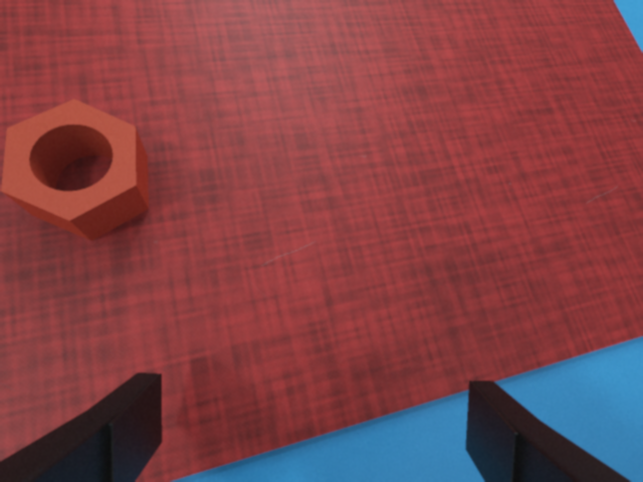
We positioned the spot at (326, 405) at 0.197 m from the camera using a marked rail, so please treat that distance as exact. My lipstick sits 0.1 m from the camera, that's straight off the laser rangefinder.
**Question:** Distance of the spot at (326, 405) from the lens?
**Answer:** 0.197 m

